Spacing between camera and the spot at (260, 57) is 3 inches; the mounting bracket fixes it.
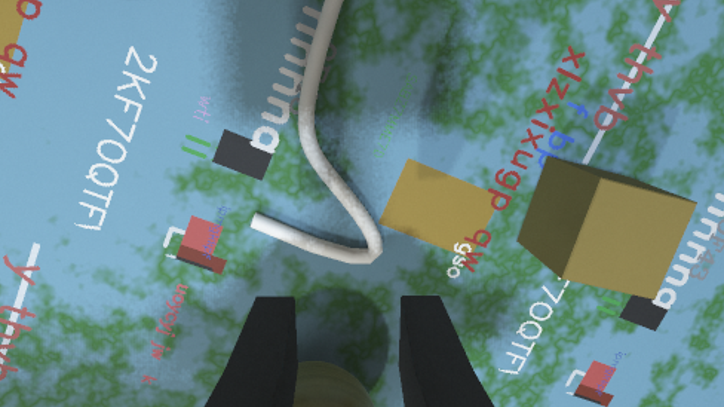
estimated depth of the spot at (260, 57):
3 inches
